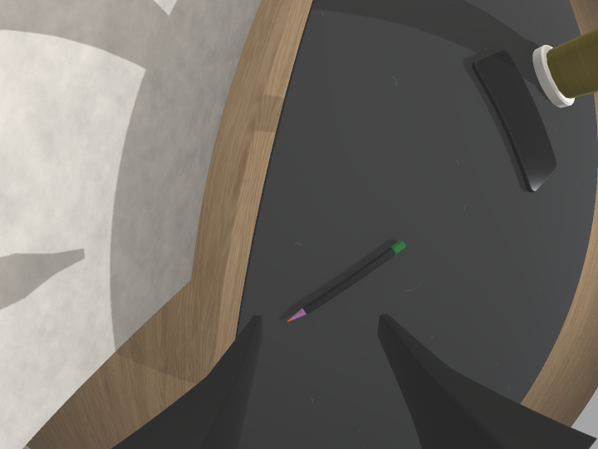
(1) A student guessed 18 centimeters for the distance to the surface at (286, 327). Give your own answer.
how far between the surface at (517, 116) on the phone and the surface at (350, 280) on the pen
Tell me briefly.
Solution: Estimated: 25.5 centimeters.
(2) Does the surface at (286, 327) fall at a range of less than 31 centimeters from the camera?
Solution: yes
